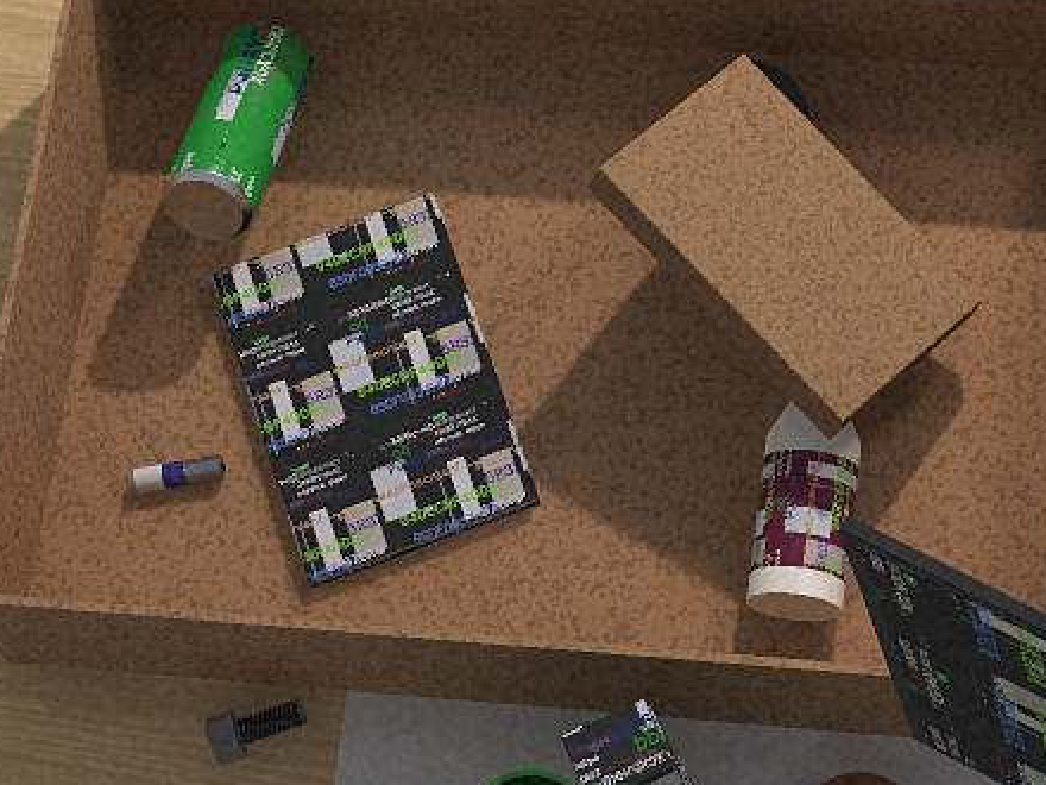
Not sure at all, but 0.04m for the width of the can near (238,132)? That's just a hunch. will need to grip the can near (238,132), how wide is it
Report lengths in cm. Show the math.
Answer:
Depth ≈ 251.5 cm
Opposite edges: (195, 112), (278, 148)
Span in the image = √((278 - 195)² + (148 - 112)²) = 90 px
Focal length ≈ 4460 px
Physical span = depth · span in the image / focal length = 251.5 · 90 / 4460 = 5.1 cm
